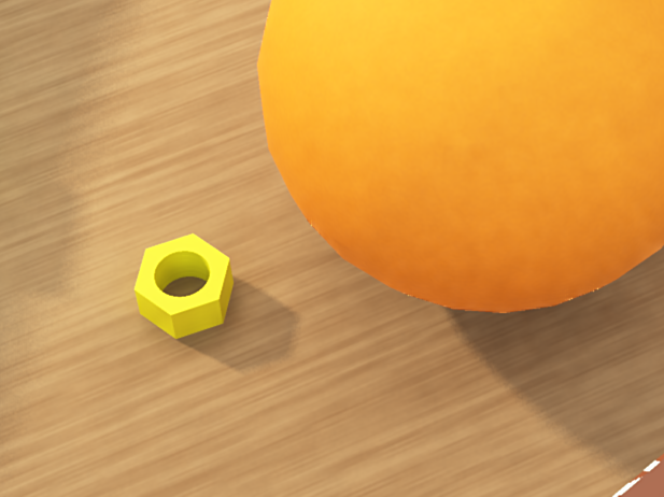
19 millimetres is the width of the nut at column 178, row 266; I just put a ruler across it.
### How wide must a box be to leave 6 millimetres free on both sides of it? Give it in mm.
31

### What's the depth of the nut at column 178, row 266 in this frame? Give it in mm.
510

